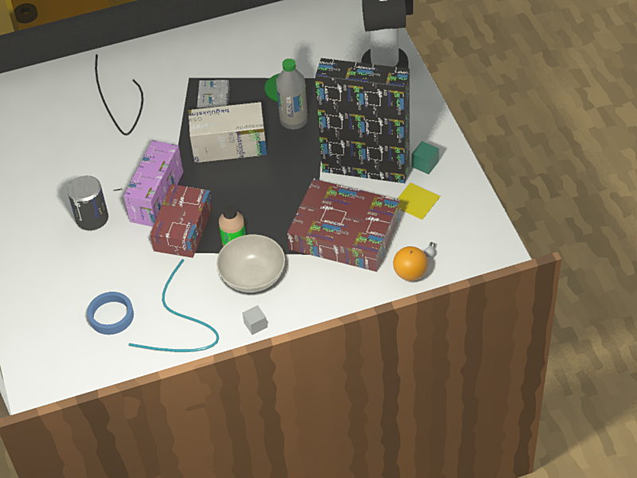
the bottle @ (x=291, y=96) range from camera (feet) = 10.5
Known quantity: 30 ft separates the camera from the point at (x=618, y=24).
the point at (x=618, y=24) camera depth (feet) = 30
